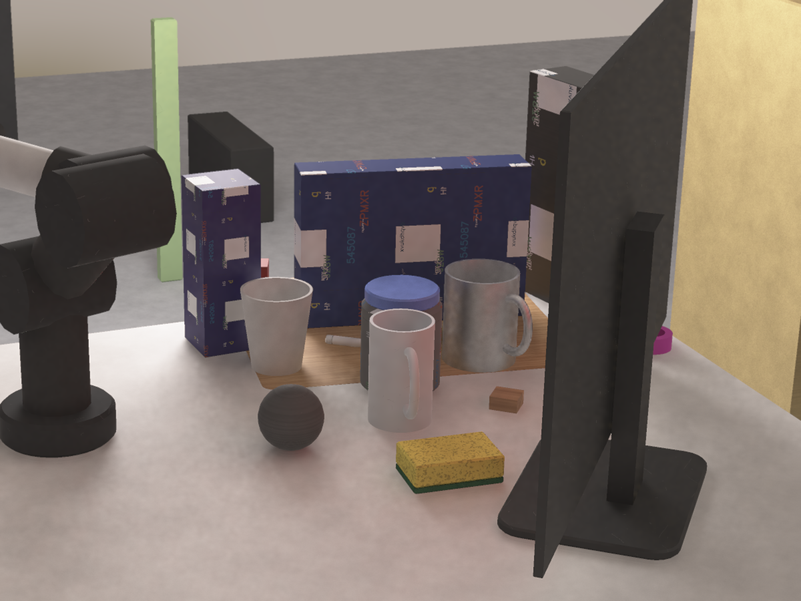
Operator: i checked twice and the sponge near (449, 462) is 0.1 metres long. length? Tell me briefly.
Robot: 0.1 metres, as you mentioned.
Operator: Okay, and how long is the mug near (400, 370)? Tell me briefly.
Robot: 0.12 metres.
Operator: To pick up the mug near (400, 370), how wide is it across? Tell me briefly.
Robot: 0.06 metres wide.
